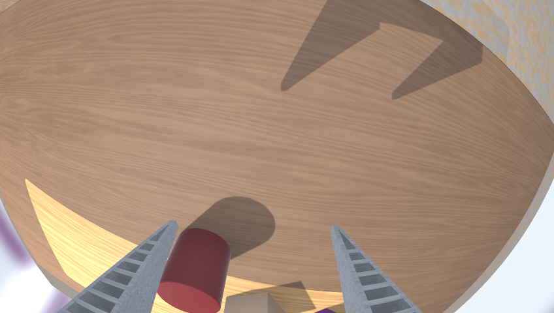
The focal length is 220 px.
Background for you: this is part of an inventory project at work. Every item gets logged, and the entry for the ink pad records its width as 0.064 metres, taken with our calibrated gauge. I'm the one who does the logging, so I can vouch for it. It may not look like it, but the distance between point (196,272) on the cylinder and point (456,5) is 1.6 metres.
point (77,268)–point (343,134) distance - 0.535 metres.
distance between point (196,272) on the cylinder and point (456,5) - 1.6 metres.
